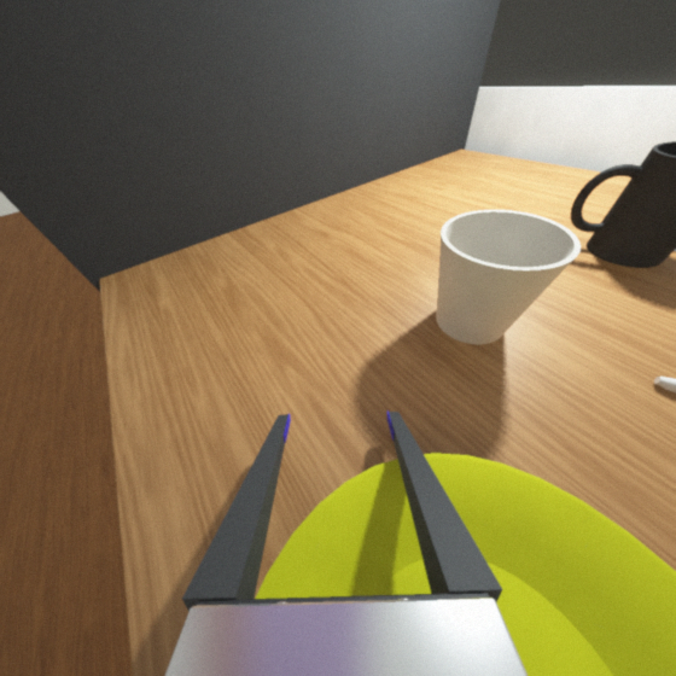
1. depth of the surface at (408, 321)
24.7 cm
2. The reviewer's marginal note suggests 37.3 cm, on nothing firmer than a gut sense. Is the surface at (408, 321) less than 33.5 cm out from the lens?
yes
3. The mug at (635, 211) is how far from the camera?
24.8 cm
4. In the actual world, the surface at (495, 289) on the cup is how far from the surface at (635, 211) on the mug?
22.5 cm
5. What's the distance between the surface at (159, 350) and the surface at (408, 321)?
24.7 cm
